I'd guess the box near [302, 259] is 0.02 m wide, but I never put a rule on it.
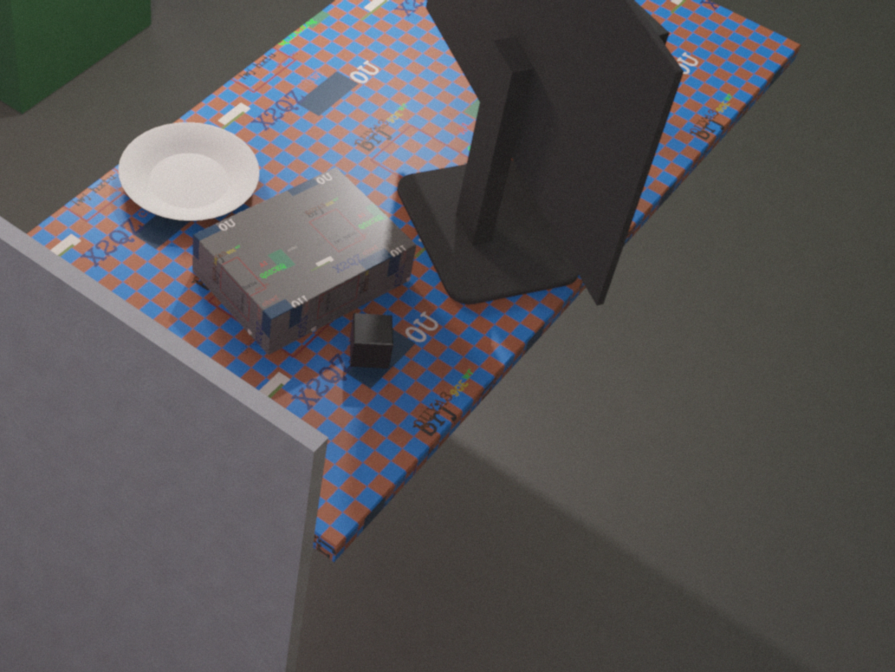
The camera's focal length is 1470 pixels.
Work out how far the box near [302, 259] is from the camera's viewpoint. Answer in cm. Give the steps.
Real span ≈ 22.0 cm
Opposite edges: (220, 300), (384, 213)
Span in pixels = sqrt((384 - 220)^2 + (300 - 213)^2) = 186 px
Distance = focal length * real span / span in pixels = 1470 * 22.0 / 186 = 173.9 cm
